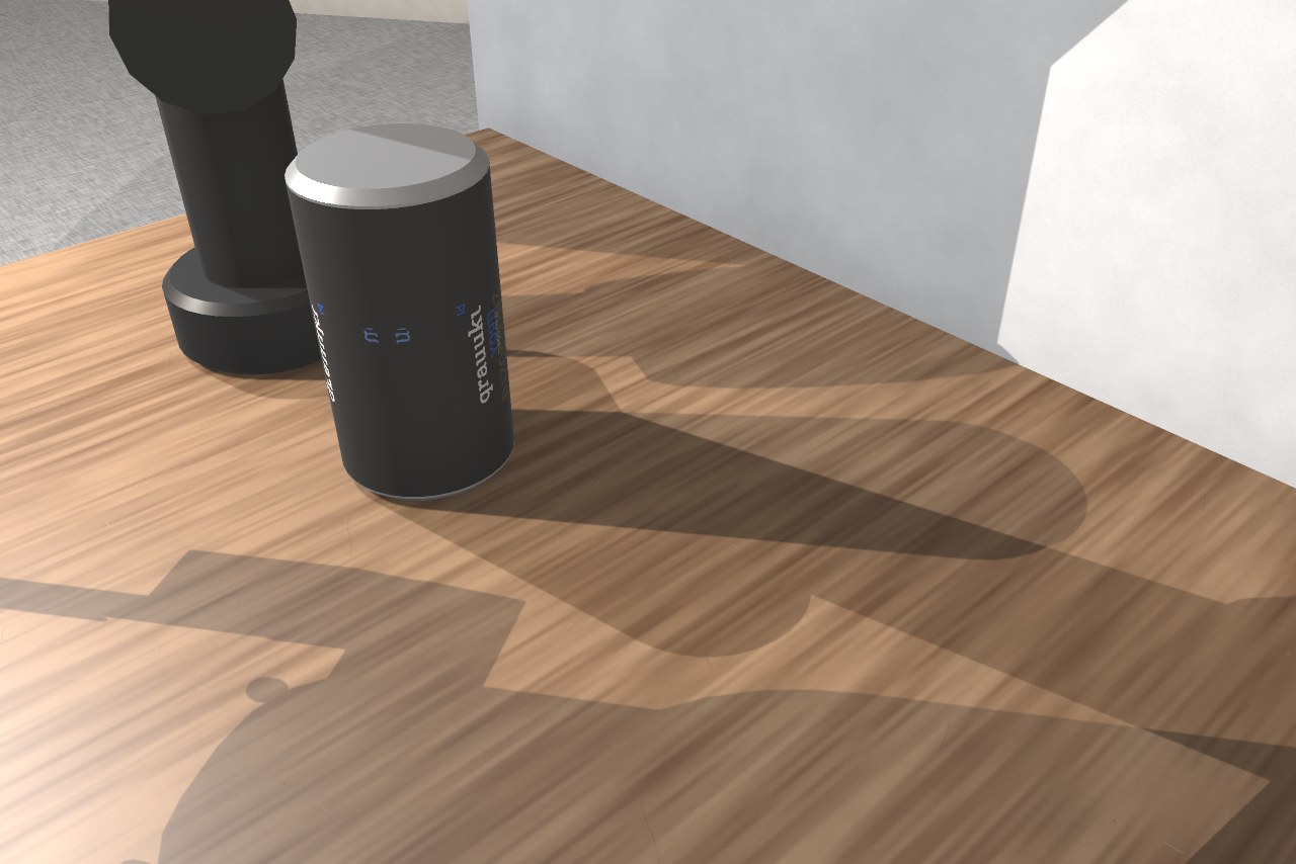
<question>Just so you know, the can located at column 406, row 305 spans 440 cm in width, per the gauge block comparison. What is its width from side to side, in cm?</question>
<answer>Roughly 6.3 cm. The 440 cm figure must have the wrong number or unit.</answer>
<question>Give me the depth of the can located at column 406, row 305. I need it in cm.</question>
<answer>35.3 cm</answer>
